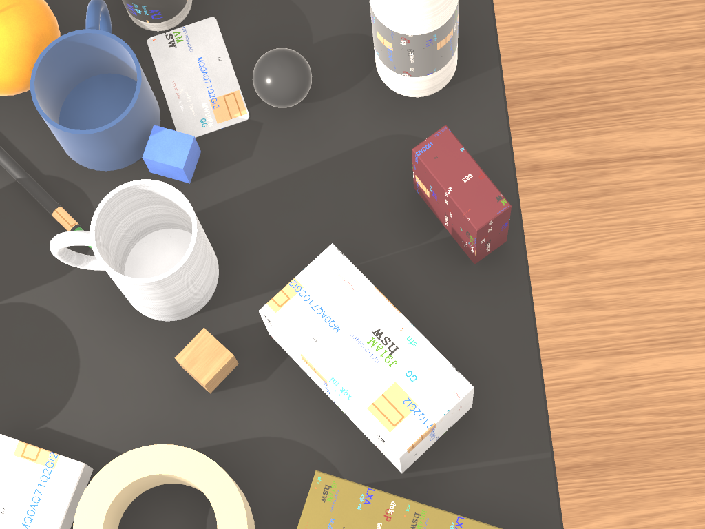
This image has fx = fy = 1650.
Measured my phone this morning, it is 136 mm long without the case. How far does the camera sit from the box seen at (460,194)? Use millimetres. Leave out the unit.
1090
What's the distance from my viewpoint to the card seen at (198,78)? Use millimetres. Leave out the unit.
1212
